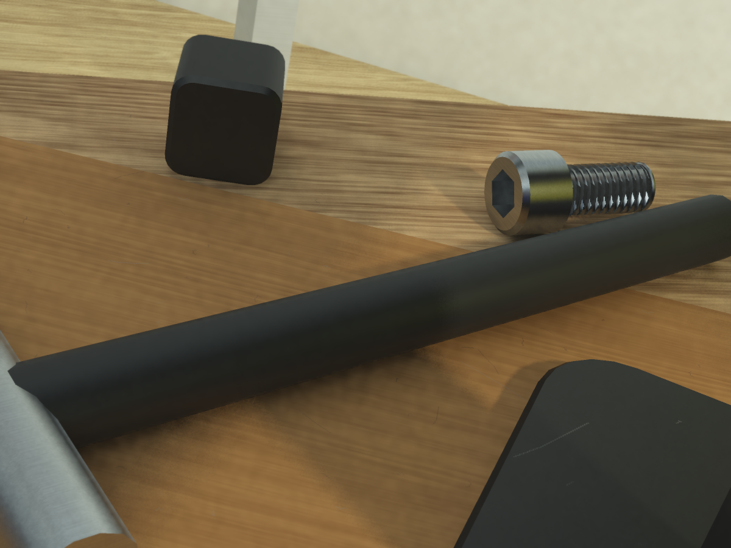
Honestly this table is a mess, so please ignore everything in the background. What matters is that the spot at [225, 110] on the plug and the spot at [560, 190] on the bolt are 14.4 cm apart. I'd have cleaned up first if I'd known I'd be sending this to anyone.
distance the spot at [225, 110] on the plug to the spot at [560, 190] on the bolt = 14.4 cm
